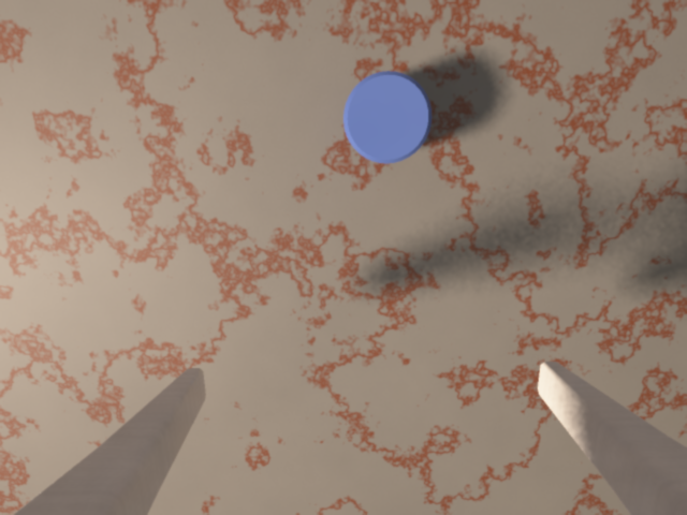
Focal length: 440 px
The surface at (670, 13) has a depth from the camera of 15 cm.
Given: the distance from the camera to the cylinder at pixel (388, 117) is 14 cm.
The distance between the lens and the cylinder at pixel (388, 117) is 14 cm.
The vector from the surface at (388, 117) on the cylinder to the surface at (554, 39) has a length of 8 cm.
